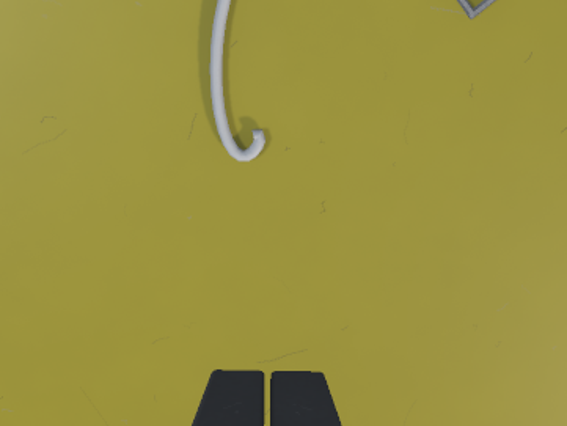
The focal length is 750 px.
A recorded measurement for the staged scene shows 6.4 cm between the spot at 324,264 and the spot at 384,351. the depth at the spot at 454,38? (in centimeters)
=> approx. 35.9 cm
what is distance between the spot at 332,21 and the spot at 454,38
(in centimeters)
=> approx. 5.9 cm
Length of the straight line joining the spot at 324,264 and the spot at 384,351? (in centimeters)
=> 6.4 cm
